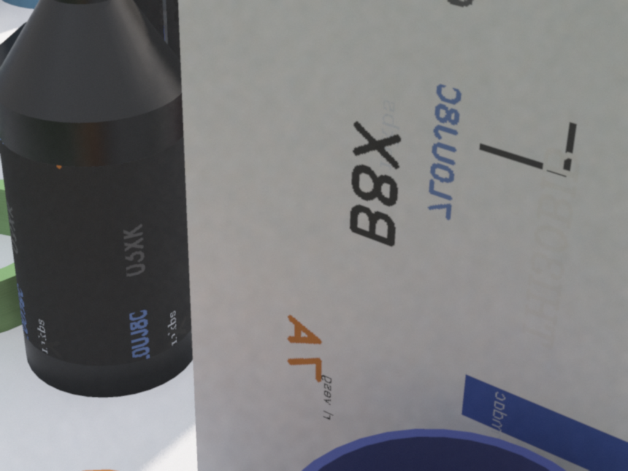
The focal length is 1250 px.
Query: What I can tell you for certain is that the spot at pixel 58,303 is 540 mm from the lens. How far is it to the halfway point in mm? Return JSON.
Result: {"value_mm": 270}
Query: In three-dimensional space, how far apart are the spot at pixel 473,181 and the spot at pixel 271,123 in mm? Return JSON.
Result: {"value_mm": 73}
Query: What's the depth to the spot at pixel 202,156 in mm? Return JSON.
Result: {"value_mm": 422}
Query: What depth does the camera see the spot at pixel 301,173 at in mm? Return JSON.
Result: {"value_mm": 399}
